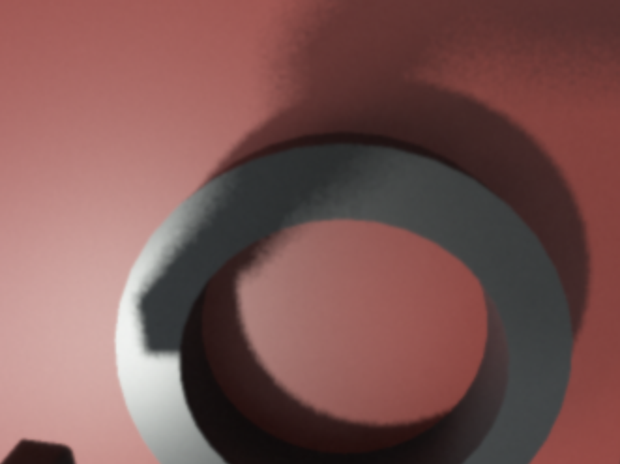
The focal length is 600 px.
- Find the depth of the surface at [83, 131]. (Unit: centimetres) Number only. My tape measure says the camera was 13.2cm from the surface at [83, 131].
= 13.2
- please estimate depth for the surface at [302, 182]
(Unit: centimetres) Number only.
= 11
